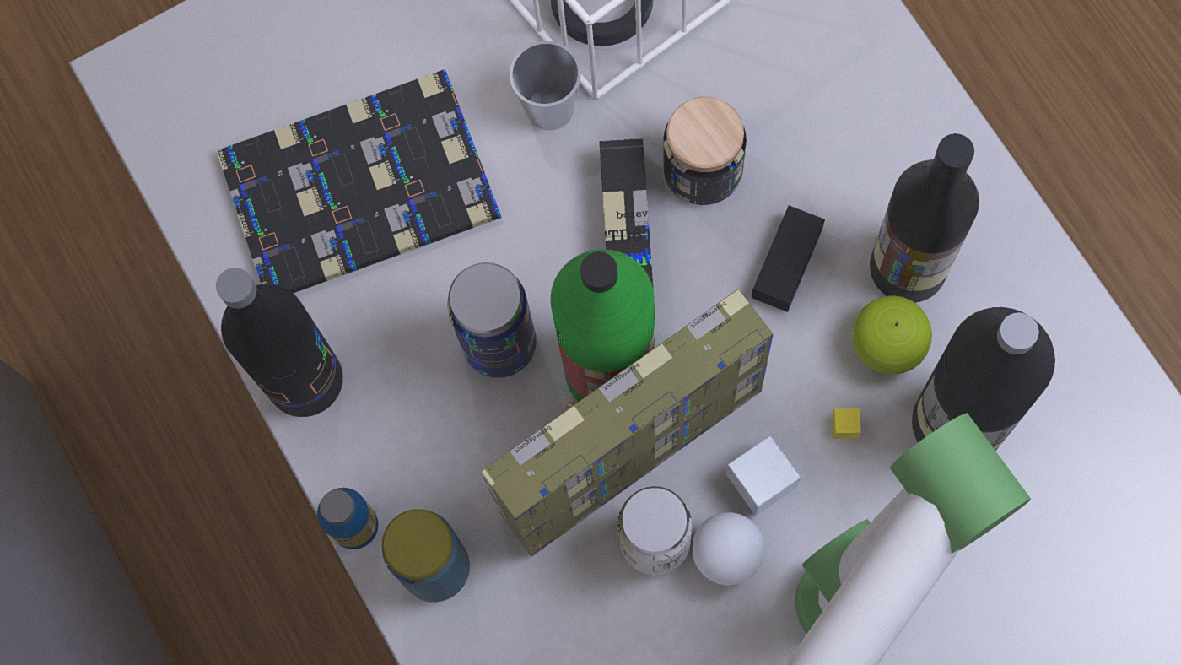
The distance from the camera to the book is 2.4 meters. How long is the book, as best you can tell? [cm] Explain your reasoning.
Distance = 240.0 cm (your figure)
Endpoints: (241, 226), (473, 143)
Size in the image = √((473 - 241)² + (226 - 143)²) = 246 px
Focal length ≈ 1810 px
Actual size = distance × size in the image / focal length = 240.0 × 246 / 1810 = 32.6 cm
